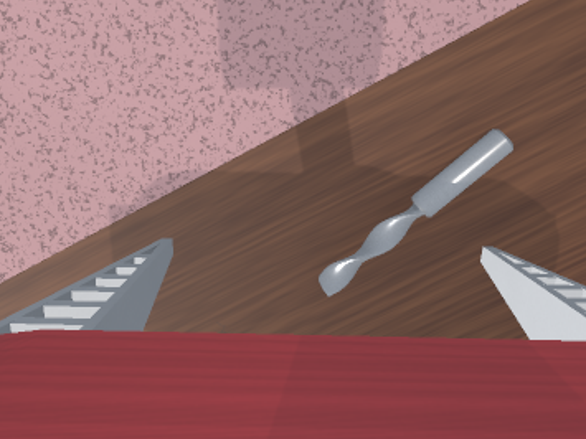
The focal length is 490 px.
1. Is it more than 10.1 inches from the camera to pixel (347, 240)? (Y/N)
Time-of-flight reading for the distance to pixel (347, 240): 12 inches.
Y
